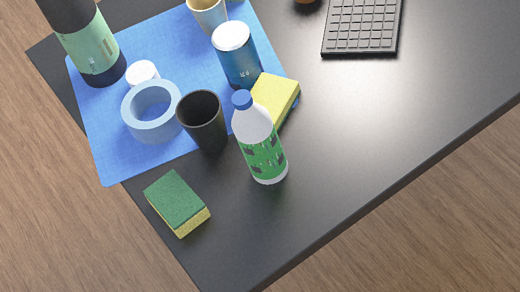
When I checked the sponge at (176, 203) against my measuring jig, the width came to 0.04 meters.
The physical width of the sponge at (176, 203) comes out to 0.04 meters.
